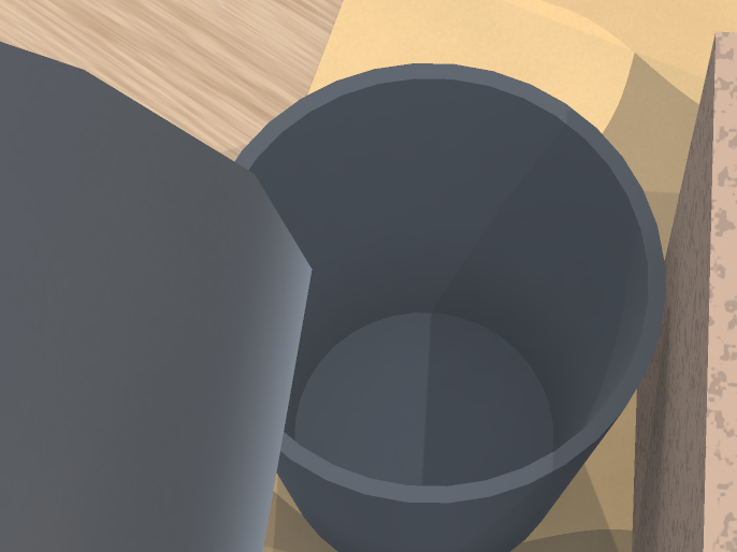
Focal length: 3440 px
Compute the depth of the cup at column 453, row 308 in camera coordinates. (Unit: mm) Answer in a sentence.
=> The depth at the cup at column 453, row 308 is 689 mm.
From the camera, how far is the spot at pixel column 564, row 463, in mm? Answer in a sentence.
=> Measured from the camera, the spot at pixel column 564, row 463 is 589 mm away.
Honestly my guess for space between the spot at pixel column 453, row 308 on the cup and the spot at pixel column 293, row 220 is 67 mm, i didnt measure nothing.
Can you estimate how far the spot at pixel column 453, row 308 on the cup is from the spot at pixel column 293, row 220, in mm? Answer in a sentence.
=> As the crow flies, the spot at pixel column 453, row 308 on the cup to the spot at pixel column 293, row 220 is 63 mm.
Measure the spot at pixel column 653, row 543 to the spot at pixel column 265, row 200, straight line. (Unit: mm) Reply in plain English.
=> Straight-line distance, the spot at pixel column 653, row 543 to the spot at pixel column 265, row 200: 315 mm.
